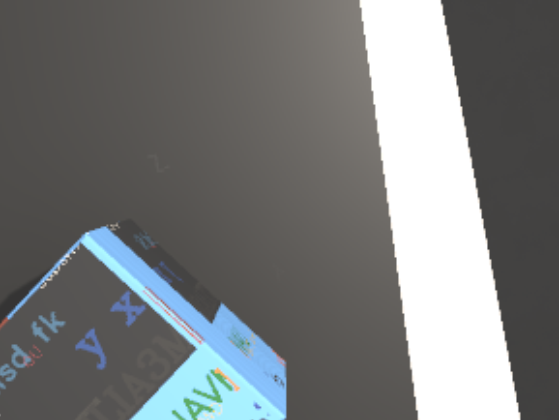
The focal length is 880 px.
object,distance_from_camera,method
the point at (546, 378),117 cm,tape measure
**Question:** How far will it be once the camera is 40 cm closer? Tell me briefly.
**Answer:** That would be 77 cm.

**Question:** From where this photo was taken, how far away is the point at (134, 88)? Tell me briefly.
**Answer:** That's 26 cm.

